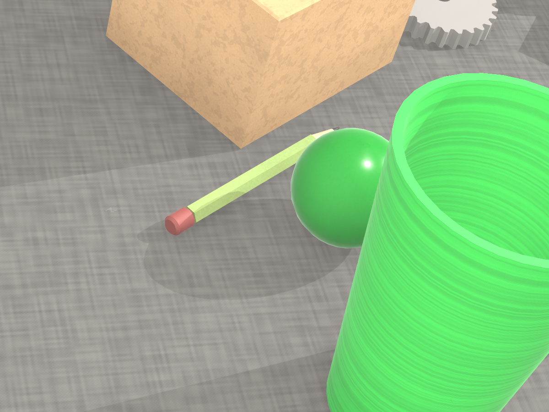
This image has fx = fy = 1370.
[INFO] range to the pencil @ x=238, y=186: 49.5 centimetres
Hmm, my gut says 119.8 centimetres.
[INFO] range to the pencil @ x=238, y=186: 49.5 centimetres
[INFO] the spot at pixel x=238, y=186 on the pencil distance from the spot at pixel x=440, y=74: 12.9 centimetres
